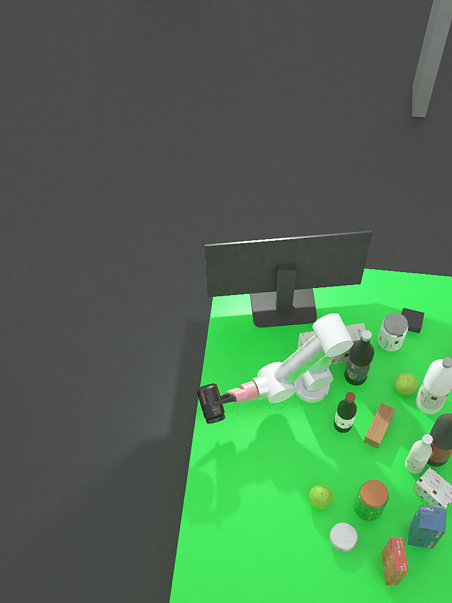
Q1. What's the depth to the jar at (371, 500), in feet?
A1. 8.9 feet.

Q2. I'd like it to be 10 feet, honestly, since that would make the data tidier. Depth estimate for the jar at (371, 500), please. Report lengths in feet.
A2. 8.9 feet.

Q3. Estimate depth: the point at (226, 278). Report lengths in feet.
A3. 9.8 feet.

